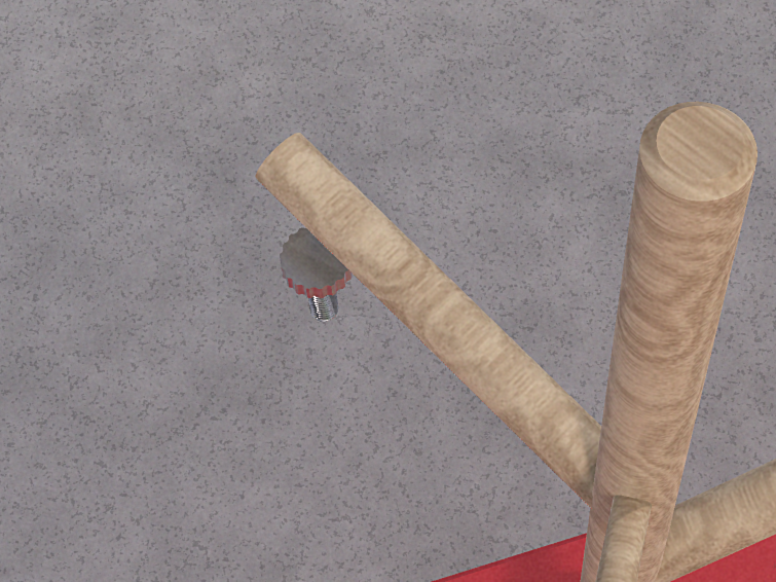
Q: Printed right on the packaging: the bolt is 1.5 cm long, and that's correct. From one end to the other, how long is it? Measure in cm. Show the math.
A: Physical size: about 1.5 cm (given)
Answer: 1.5 cm
